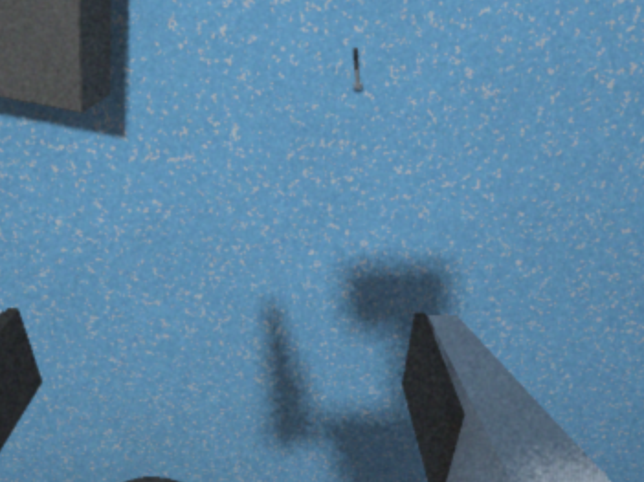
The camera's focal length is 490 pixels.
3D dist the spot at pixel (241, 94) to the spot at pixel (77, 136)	99 millimeters
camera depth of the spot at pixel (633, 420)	427 millimeters
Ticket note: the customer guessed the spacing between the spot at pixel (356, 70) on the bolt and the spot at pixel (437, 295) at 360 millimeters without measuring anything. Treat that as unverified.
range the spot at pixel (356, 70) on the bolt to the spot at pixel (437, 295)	167 millimeters
